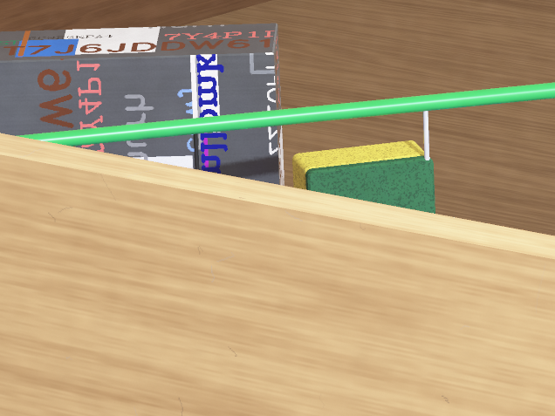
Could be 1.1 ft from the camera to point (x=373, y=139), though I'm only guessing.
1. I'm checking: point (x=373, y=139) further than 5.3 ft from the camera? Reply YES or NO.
YES
